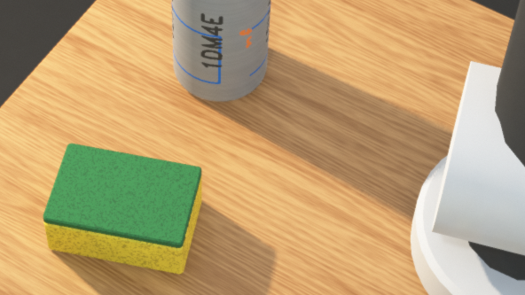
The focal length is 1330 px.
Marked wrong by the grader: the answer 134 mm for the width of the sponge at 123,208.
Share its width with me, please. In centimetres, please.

Approx. 9.2 centimetres

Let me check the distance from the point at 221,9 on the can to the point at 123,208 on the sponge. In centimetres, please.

Approx. 13.8 centimetres

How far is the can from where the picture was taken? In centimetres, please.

Approx. 84.3 centimetres

